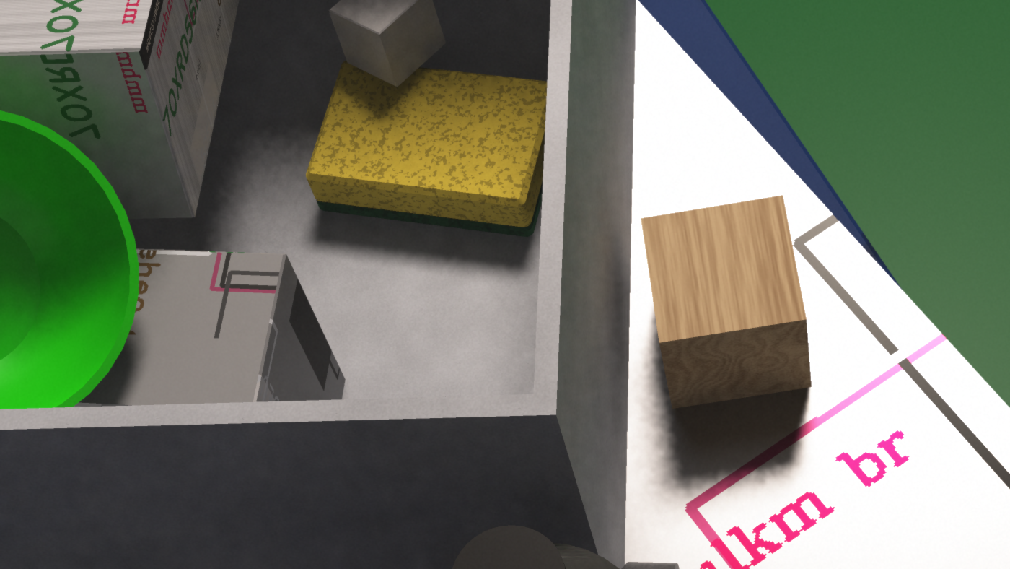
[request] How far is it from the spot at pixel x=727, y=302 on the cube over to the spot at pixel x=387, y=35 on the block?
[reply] 169mm
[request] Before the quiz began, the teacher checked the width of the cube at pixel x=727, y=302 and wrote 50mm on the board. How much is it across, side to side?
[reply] 50mm
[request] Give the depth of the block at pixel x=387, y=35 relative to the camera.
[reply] 822mm
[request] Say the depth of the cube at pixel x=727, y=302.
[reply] 751mm
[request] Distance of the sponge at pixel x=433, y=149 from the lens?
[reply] 828mm
